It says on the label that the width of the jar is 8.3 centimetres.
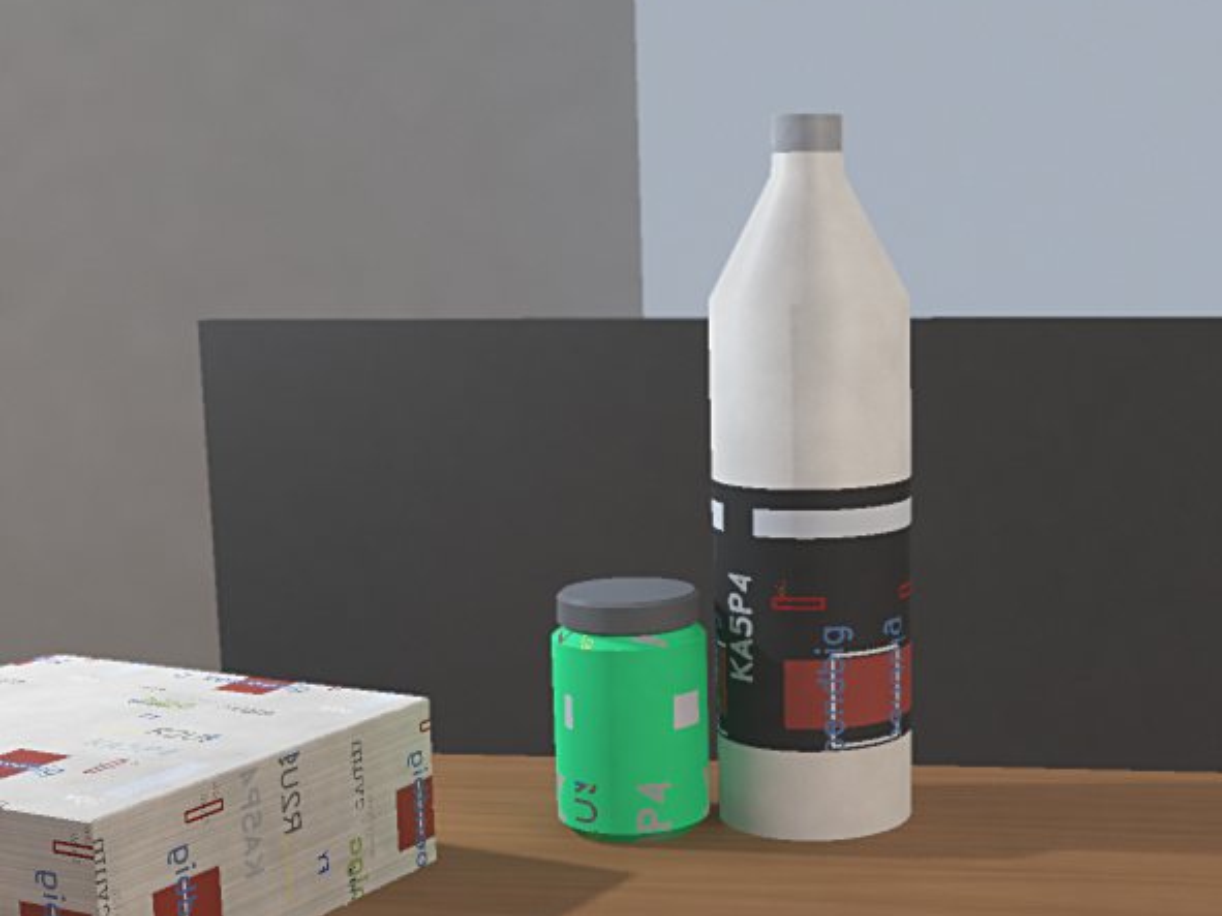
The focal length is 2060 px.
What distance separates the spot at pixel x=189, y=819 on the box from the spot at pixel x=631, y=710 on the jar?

26.1 centimetres

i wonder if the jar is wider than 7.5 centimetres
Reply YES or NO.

YES

